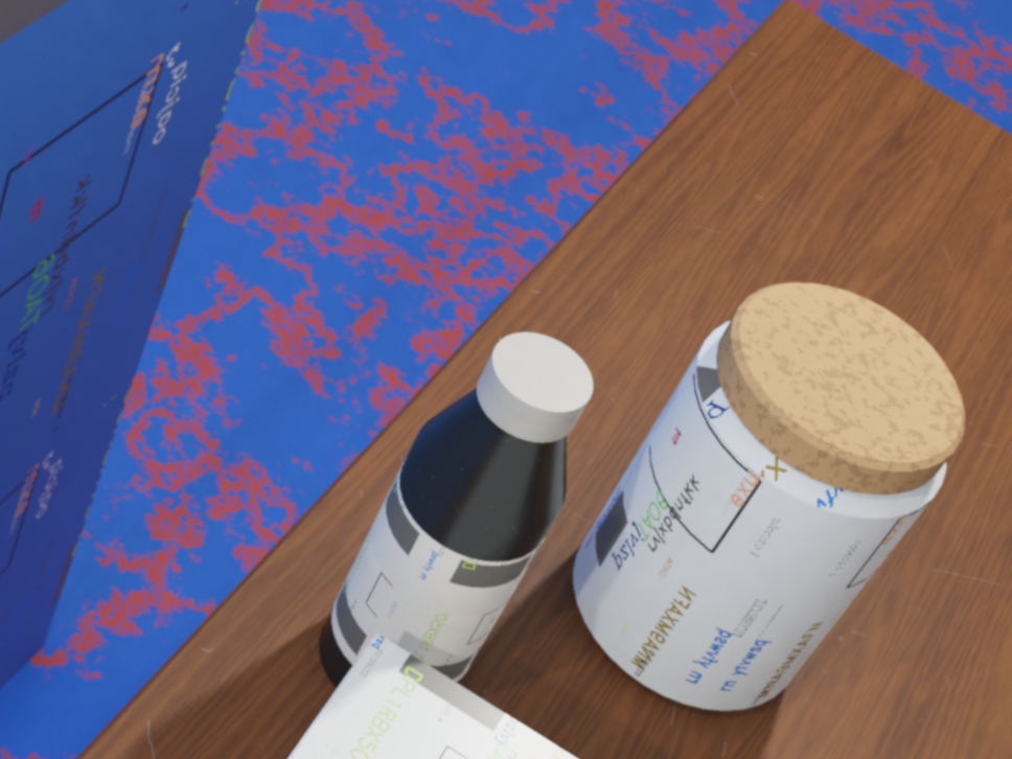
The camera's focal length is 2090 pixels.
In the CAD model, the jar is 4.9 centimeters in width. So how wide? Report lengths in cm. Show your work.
Real span ~ 4.9 cm (as stated)
There's nothing to calculate: the width is 4.9 cm.
